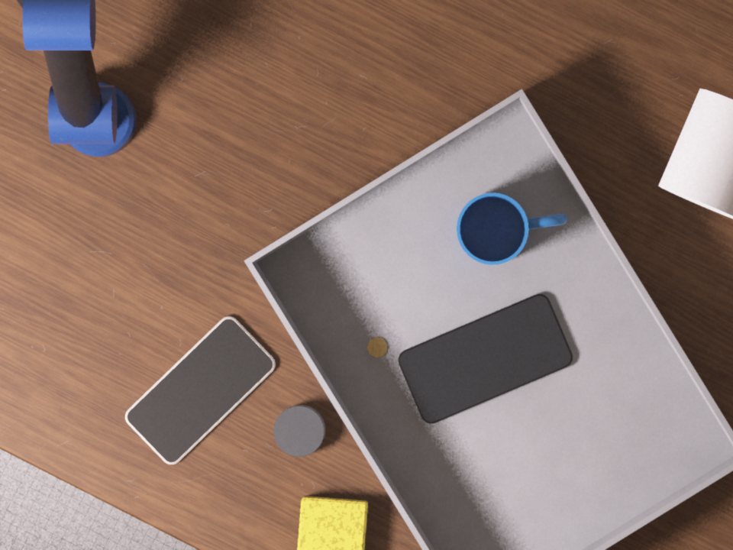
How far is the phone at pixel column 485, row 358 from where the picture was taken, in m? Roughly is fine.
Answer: 3.6
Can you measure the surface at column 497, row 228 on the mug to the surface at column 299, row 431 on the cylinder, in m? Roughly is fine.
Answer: 0.3
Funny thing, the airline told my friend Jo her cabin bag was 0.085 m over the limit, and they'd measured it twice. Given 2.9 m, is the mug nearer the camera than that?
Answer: no
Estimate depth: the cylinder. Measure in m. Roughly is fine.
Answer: 3.5
